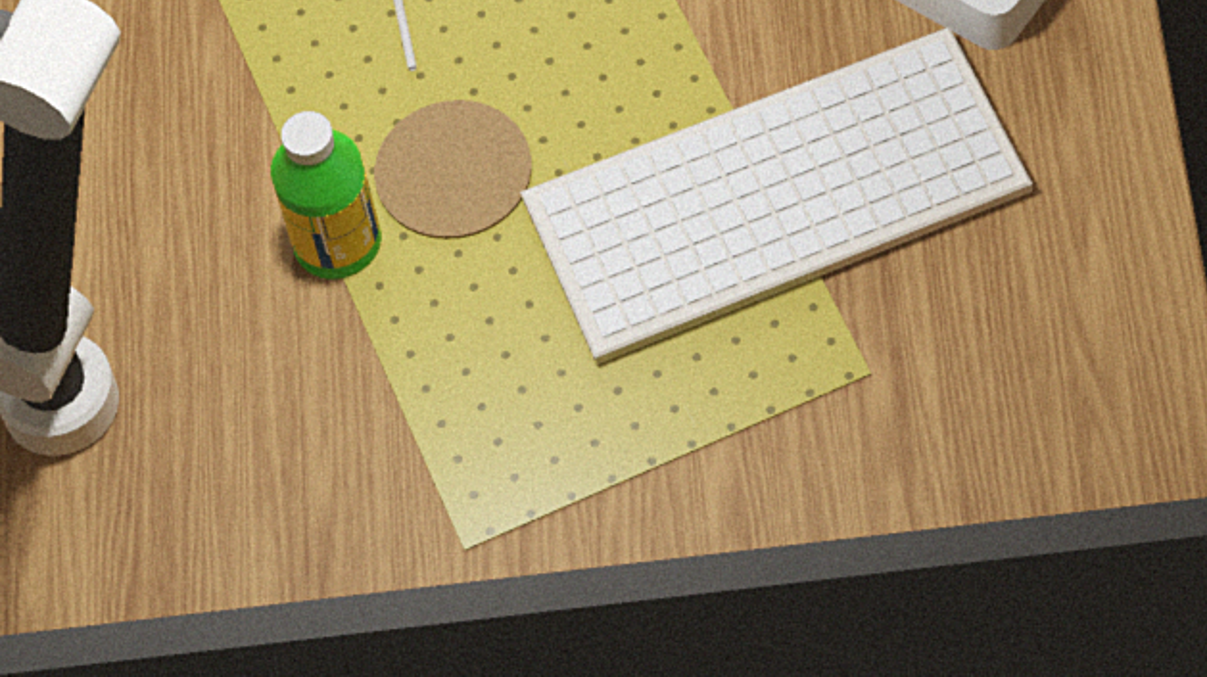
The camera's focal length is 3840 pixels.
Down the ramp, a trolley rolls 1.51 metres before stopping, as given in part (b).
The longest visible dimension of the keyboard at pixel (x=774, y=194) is 0.3 metres.
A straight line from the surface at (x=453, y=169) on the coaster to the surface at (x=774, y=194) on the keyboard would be 0.21 metres long.
